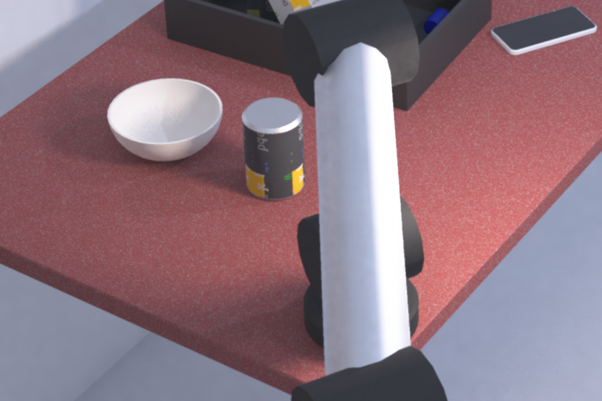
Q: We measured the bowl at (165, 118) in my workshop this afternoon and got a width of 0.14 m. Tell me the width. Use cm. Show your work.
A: True size = 14.0 cm (as stated)
There's nothing to calculate: the width is 14.0 cm.
